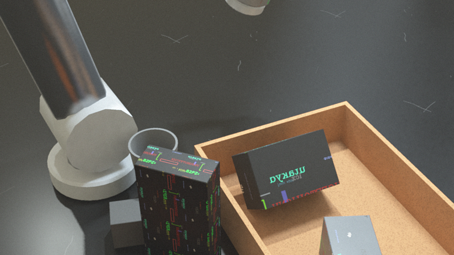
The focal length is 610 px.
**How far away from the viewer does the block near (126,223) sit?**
80.2 centimetres

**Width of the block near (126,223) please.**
4 centimetres

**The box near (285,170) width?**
8.2 centimetres

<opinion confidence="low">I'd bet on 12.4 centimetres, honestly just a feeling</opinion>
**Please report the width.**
8.2 centimetres

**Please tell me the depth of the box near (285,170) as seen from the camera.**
83.2 centimetres

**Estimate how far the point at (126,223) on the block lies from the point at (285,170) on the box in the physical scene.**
22.5 centimetres

